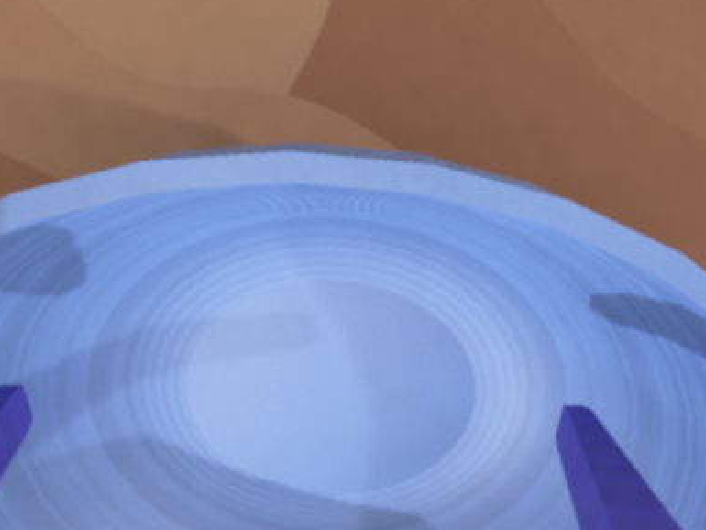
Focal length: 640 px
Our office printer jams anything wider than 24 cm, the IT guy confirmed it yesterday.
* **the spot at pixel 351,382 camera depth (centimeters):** 13
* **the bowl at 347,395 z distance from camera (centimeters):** 14
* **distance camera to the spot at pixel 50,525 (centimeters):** 13
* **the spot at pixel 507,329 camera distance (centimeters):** 12
